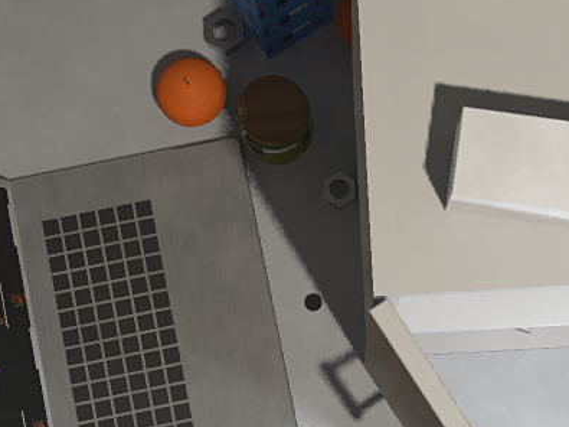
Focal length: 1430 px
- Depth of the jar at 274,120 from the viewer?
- 4.5 ft
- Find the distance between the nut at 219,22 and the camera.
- 4.9 ft
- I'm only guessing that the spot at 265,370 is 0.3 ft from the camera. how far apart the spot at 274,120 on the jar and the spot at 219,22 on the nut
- 0.5 ft
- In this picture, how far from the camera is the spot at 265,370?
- 4.7 ft
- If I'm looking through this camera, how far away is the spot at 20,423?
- 4.5 ft
